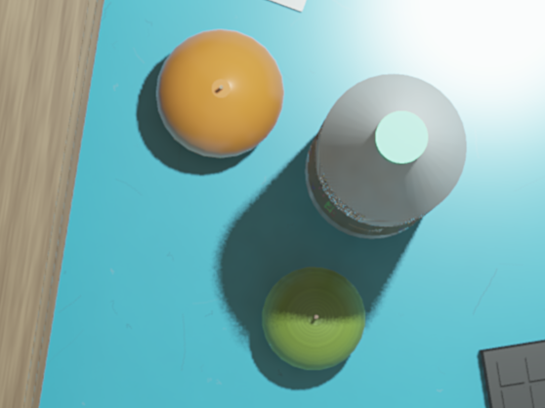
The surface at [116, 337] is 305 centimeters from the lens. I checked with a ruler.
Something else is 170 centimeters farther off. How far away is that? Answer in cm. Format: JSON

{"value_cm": 475}

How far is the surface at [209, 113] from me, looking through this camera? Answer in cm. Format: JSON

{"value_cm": 297}

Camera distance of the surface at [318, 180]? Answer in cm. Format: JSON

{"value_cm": 287}

